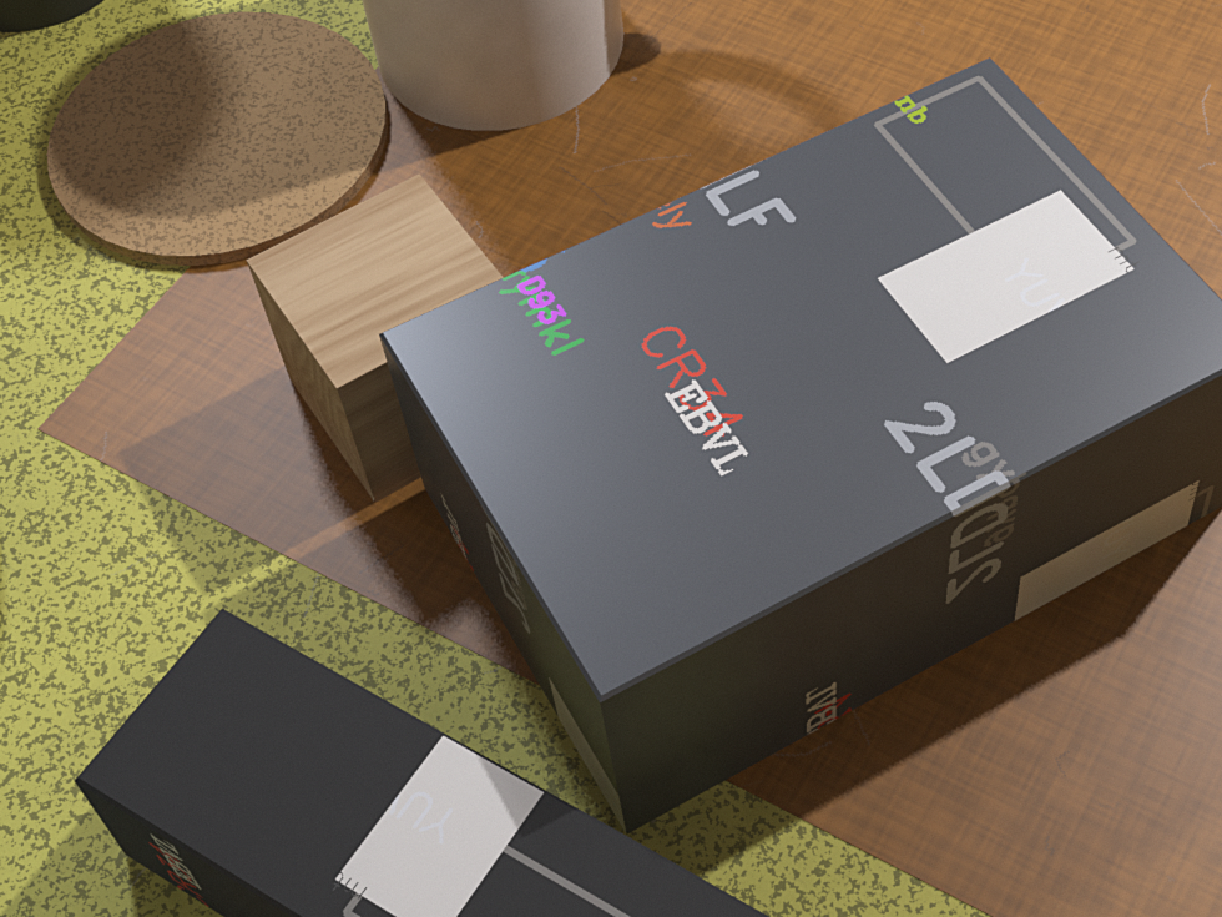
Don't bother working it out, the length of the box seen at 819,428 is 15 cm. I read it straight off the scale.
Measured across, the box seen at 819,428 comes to 10.6 cm.
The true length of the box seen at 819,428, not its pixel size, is 15 cm.
